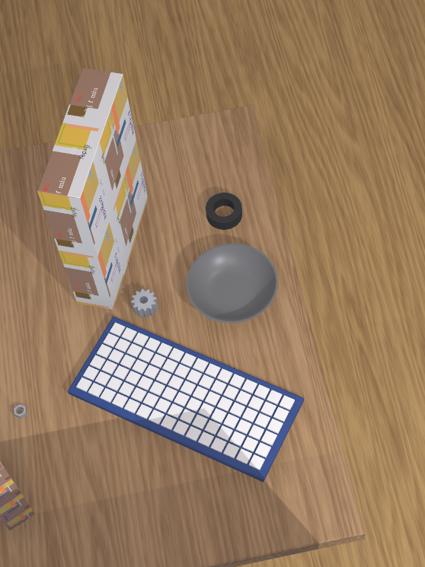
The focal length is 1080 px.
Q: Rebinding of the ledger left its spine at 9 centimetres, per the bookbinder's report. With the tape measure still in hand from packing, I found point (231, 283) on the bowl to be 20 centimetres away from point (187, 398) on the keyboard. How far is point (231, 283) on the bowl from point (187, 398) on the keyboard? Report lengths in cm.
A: 20
